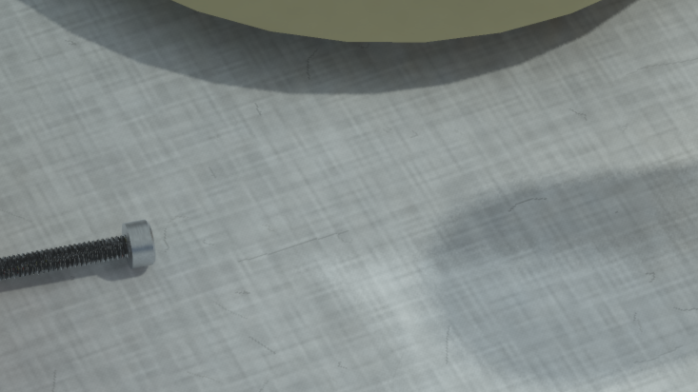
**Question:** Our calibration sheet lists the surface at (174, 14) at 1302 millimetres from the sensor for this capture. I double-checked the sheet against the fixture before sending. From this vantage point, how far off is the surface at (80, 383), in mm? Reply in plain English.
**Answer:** It's 1219 millimetres away.

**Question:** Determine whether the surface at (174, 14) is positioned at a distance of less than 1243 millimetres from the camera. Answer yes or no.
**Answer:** No.

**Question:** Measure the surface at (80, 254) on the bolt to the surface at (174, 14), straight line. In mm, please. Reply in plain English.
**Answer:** It comes to 95 millimetres.

